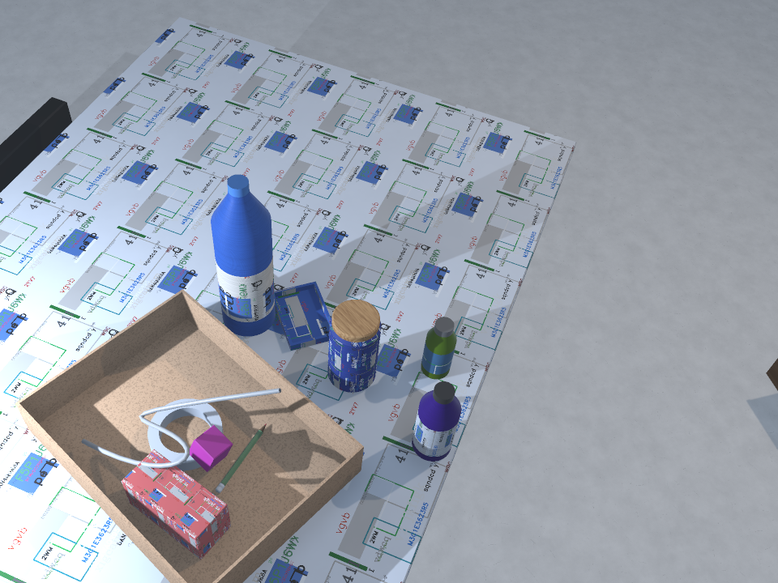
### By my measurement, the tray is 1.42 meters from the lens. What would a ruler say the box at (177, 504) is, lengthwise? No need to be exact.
It's 0.15 meters long.

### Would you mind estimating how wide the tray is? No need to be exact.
0.08 meters

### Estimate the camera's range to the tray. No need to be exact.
Using the given value, 1.42 meters.

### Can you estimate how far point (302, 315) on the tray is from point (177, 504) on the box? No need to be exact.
Straight line: 0.41 meters.

